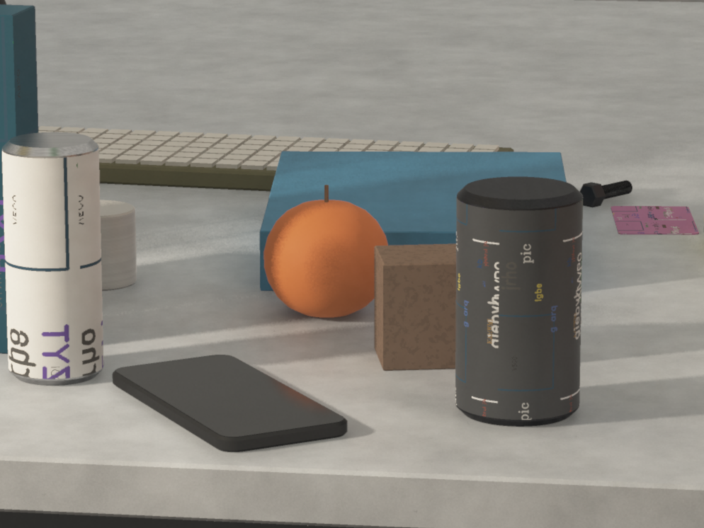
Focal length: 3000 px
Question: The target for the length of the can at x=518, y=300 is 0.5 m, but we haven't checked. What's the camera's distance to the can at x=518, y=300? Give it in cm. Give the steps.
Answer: Real size ~ 13.2 cm
Edge pixels: (518, 426), (519, 176)
Size in the image = sqrt((519 - 518)**2 + (426 - 176)**2) = 250 px
Distance from the camera = focal length * real size / size in the image = 3000 * 13.2 / 250 = 158.4 cm
